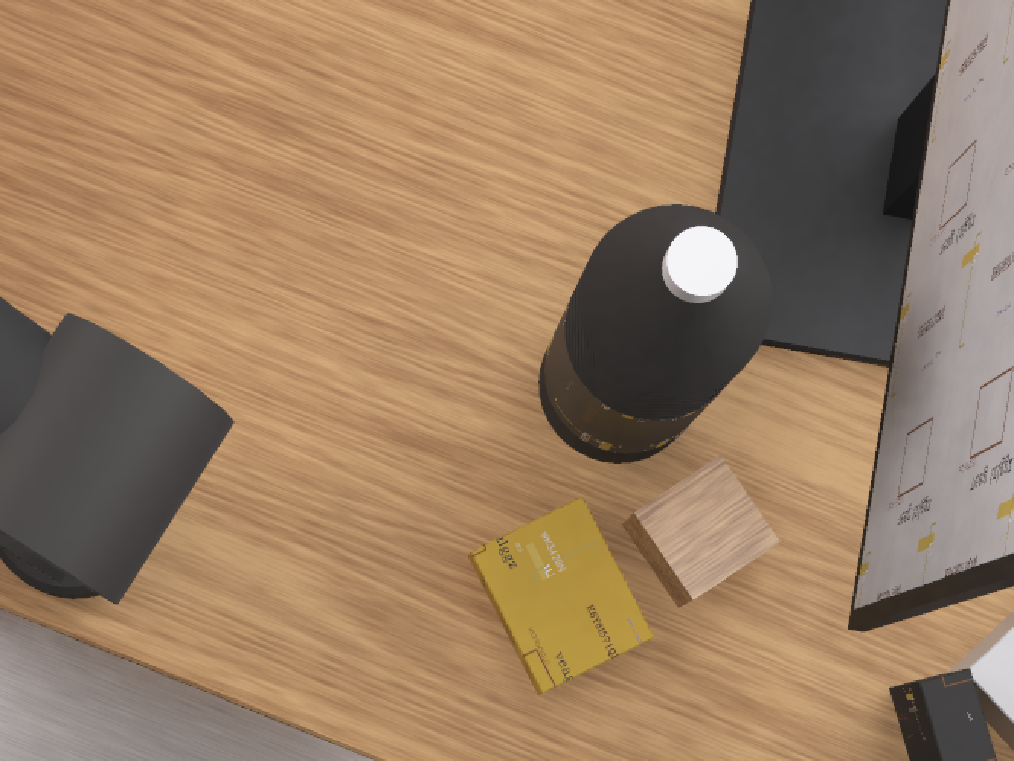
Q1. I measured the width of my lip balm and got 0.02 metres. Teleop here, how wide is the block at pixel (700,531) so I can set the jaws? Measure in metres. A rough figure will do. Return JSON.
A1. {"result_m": 0.06}

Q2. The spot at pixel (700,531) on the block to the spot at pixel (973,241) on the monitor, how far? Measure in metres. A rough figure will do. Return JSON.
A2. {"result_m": 0.27}

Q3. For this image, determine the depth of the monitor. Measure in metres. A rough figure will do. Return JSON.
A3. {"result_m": 1.05}

